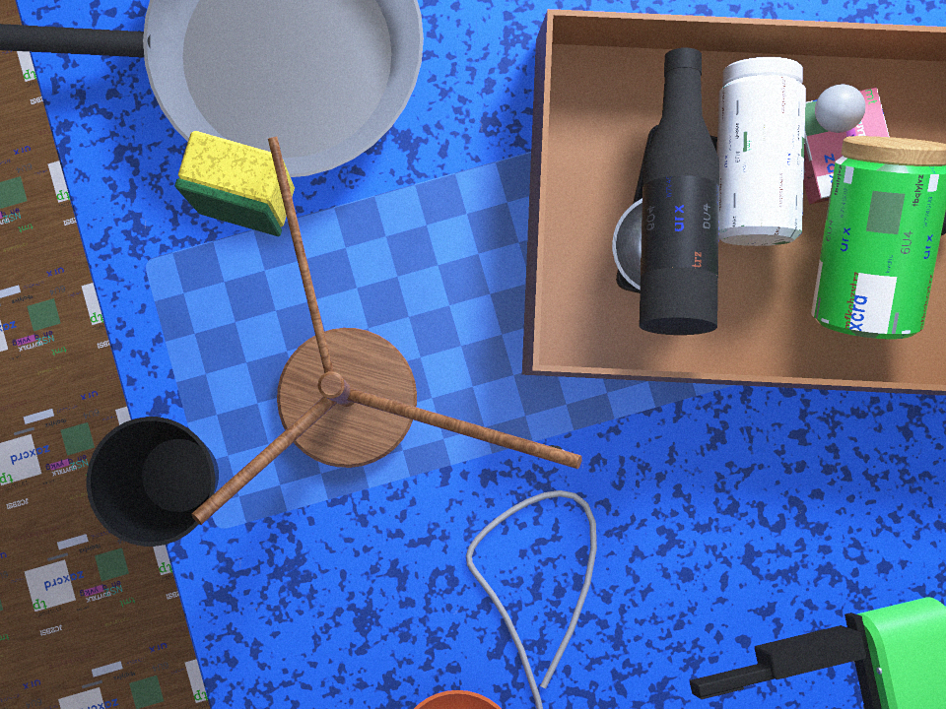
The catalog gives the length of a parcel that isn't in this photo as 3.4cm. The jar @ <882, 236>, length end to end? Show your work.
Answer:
Depth ≈ 92.0 cm
Opposite edges: (866, 337), (898, 138)
Span in pixels = √((898 - 866)² + (337 - 138)²) = 202 px
Focal length ≈ 1170 px
Real span = depth × span in pixels / focal length = 92.0 × 202 / 1170 = 15.9 cm
